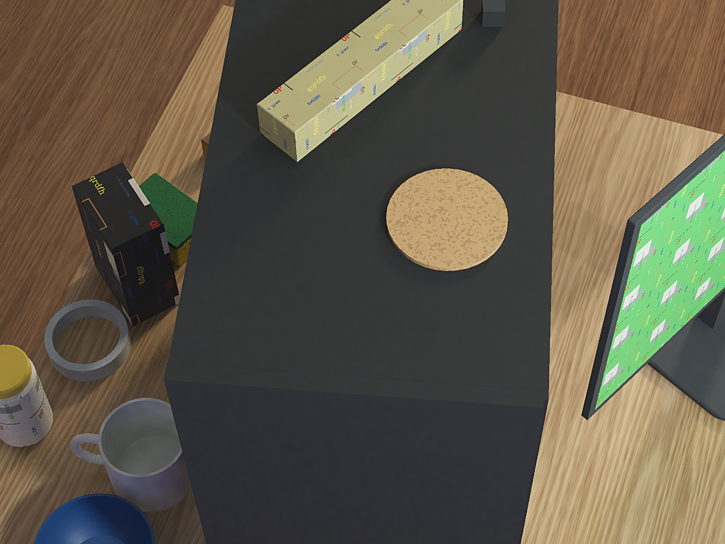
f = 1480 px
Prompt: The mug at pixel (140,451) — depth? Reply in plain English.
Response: I'd estimate 160.4 centimetres.

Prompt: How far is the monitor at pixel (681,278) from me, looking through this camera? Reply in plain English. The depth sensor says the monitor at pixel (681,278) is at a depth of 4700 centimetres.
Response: About 139.3 centimetres, going by the photo. Is 4700 centimetres a typo?

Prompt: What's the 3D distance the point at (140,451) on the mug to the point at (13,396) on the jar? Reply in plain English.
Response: Somewhere around 15.7 centimetres.

